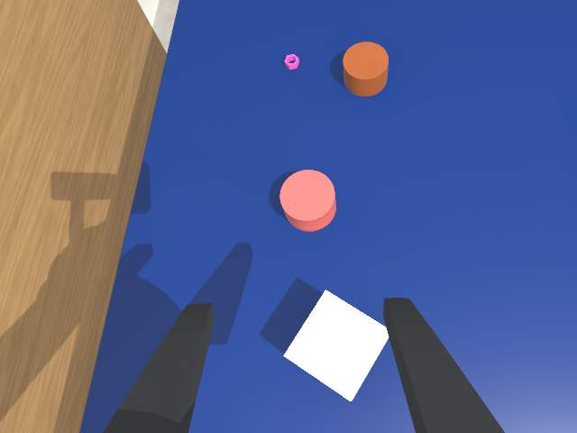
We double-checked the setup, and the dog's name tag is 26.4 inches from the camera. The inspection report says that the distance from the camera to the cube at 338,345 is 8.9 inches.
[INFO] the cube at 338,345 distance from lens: 8.9 inches
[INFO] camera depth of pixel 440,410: 3.6 inches
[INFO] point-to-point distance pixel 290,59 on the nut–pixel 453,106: 4.4 inches
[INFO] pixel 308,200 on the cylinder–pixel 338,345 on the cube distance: 3.3 inches
